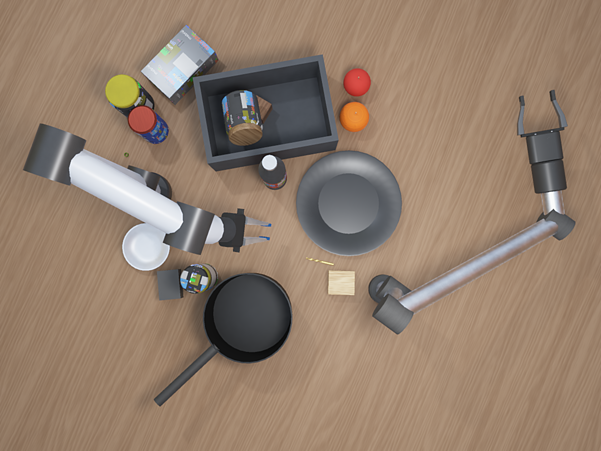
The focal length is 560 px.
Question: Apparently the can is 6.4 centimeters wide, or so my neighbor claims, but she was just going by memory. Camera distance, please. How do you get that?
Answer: Physical span ≈ 6.1 cm
Edge pixels: (138, 134), (157, 114)
Apparent span = sqrt((157 - 138)^2 + (134 - 114)^2) = 28 px
Depth = focal length * physical span / apparent span = 560 * 6.1 / 28 = 122.0 cm
